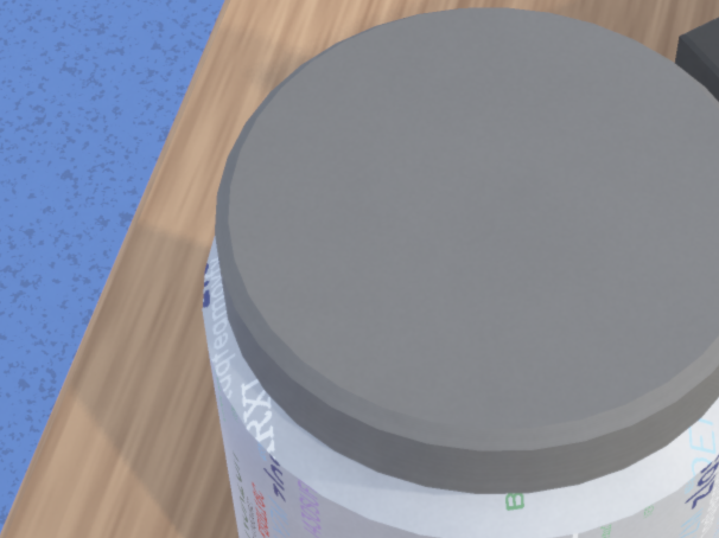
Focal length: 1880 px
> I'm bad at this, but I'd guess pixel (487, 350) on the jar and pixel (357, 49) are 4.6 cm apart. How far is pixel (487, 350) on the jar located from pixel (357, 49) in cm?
5.5 cm
